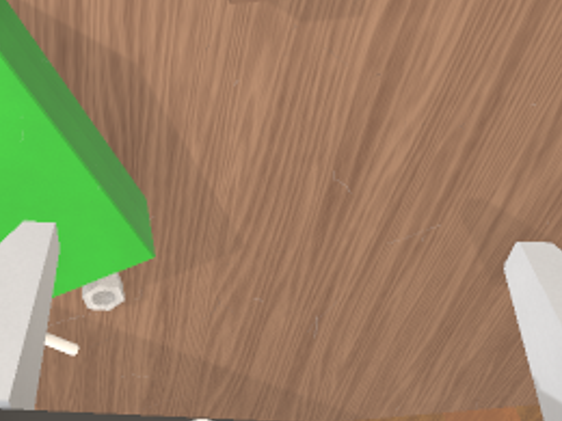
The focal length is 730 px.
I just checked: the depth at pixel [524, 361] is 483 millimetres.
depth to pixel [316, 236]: 344 millimetres
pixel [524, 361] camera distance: 483 millimetres
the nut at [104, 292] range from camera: 334 millimetres
